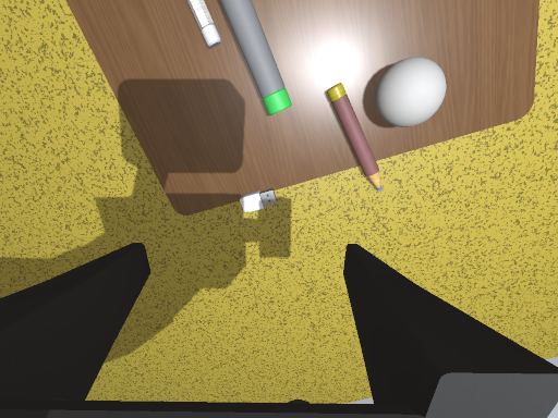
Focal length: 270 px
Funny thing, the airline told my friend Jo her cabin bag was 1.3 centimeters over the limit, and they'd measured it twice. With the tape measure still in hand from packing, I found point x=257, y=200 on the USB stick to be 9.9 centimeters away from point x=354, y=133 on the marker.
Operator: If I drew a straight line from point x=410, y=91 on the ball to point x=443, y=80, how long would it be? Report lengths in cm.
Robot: 2.3
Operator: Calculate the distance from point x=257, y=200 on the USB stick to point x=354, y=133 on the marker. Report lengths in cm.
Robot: 9.9
